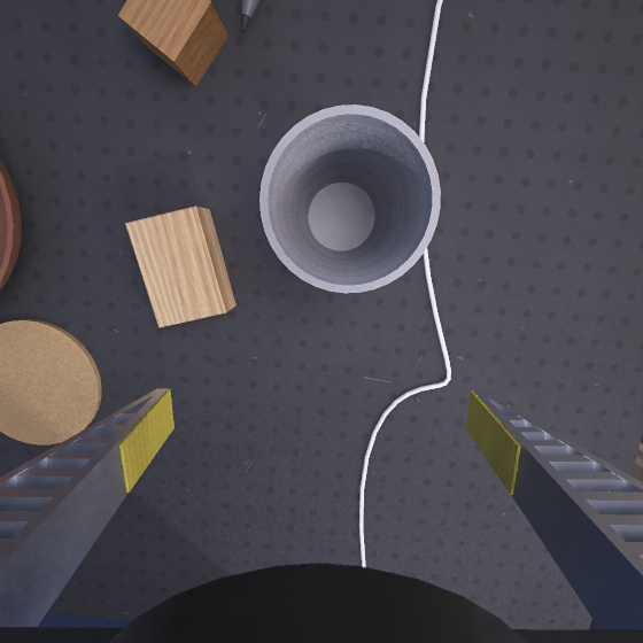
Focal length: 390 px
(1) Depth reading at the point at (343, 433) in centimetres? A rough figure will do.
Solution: 27 cm
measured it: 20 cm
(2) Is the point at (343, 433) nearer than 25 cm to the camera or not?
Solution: Yep
